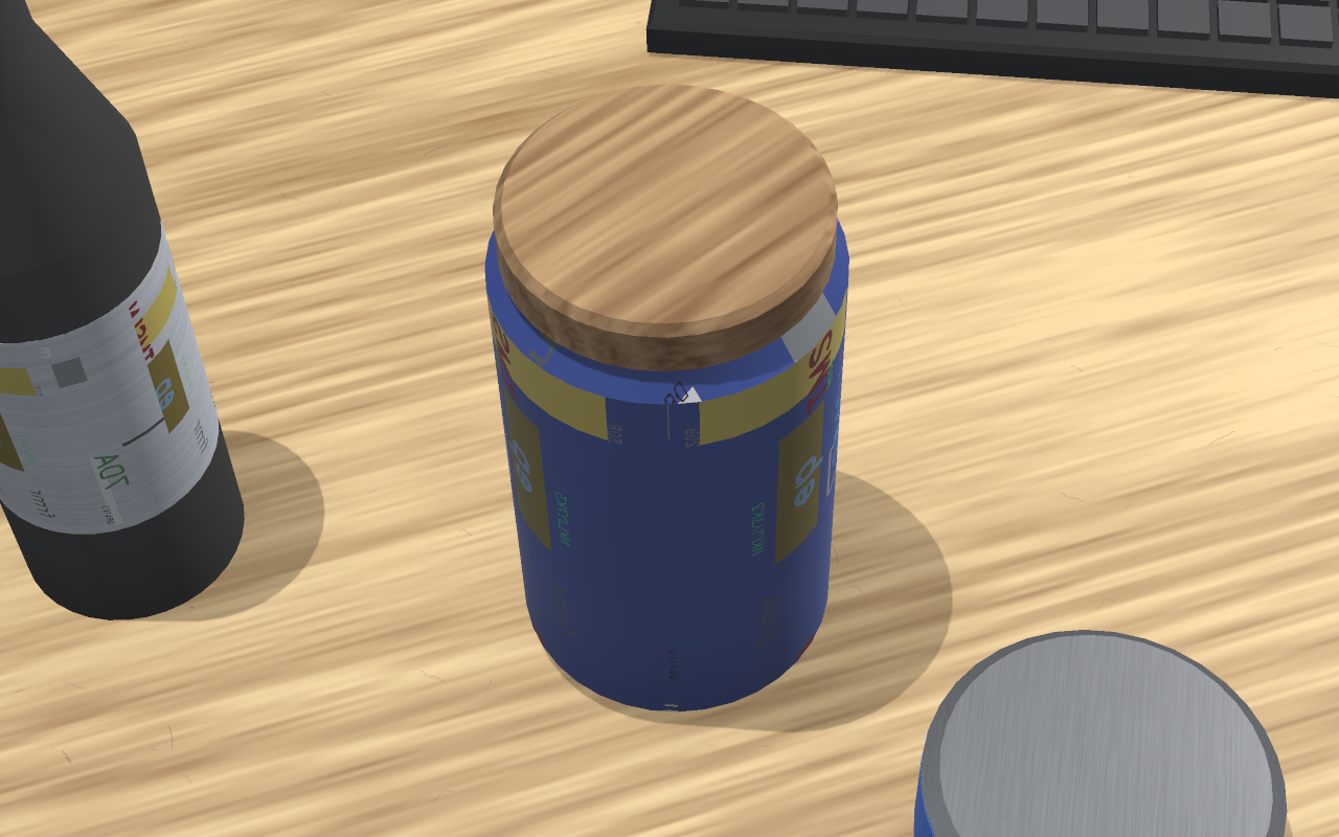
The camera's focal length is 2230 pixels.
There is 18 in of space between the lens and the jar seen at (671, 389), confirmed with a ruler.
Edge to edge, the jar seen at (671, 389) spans 3 in.
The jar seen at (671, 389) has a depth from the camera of 18 in.
